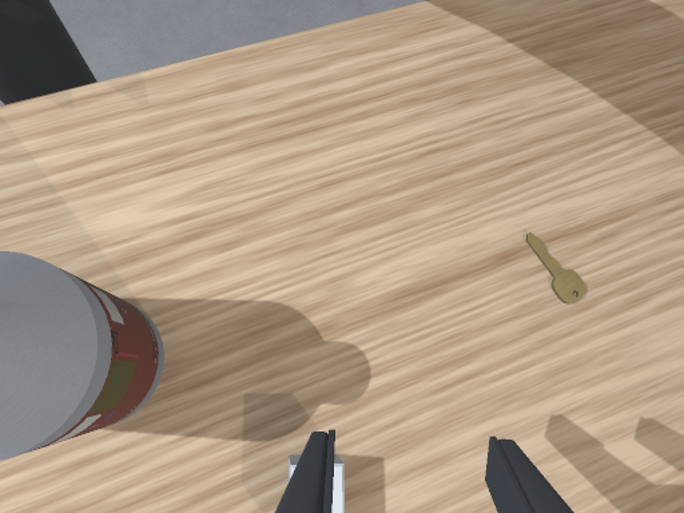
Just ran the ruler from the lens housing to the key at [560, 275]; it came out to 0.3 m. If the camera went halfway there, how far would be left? 0.15 m
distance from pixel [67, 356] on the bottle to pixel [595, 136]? 0.316 m
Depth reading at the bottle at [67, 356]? 0.153 m
